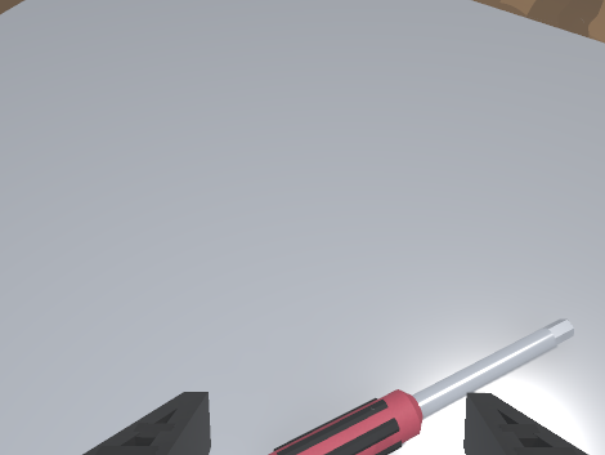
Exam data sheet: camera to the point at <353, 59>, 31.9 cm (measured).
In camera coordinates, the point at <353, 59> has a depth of 31.9 cm.
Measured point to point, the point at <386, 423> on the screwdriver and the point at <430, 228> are 10.3 cm apart.
